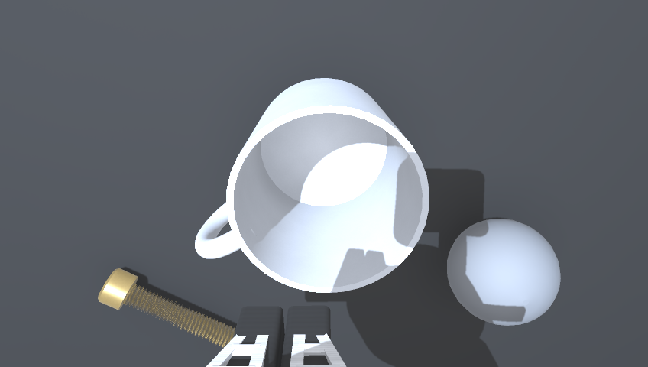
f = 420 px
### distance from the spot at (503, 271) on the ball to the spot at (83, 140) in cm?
about 26.9 cm

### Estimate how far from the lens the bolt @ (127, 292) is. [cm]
about 28.1 cm

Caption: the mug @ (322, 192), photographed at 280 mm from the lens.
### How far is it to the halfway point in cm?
14 cm

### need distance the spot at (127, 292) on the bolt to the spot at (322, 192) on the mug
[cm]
about 15 cm

